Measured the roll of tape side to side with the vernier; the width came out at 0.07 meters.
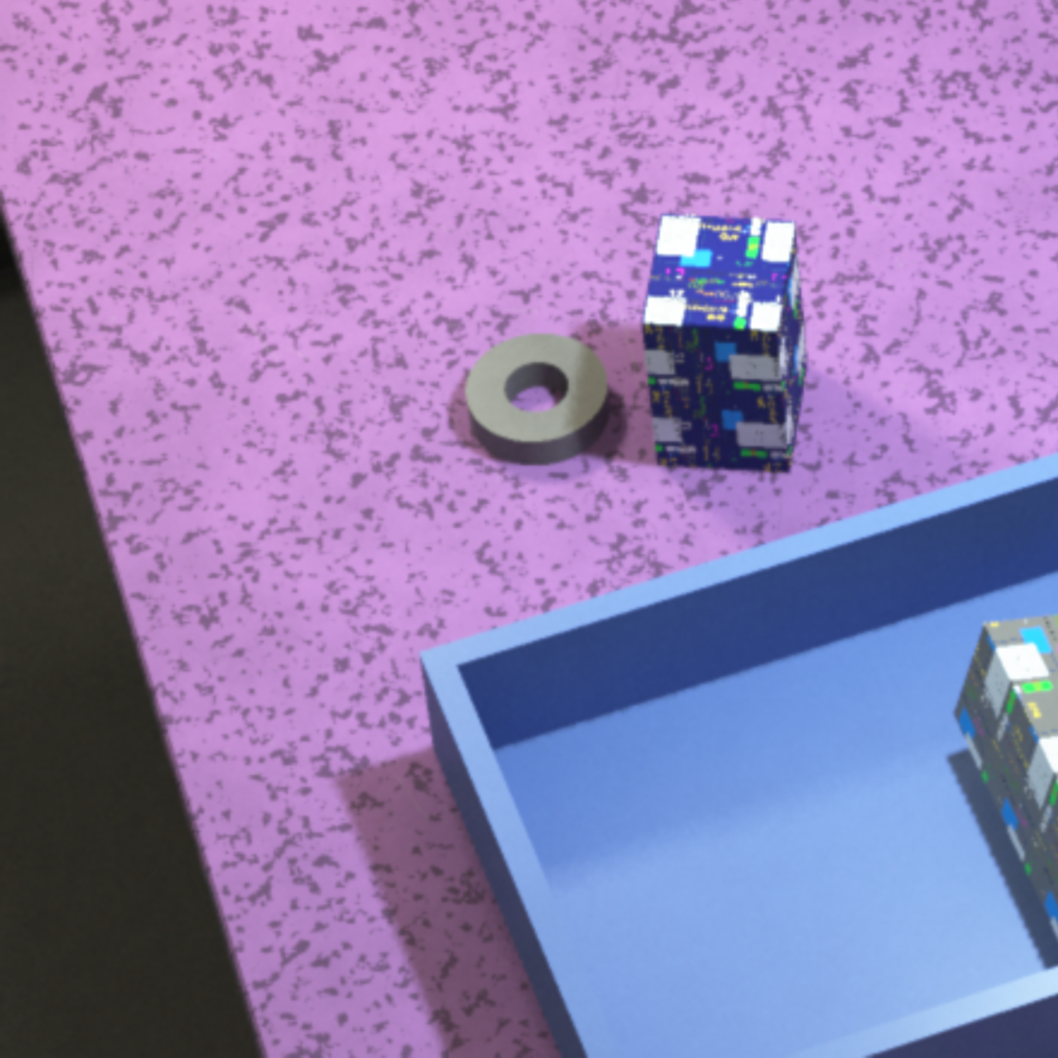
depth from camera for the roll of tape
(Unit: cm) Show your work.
Real size = 7.0 cm (given)
Endpoints: (466, 399), (608, 399)
Size in pixels = 608 - 466 = 142 px
Focal length ≈ 8480 px
Depth = focal length * real size / size in pixels = 8480 * 7.0 / 142 = 418.0 cm
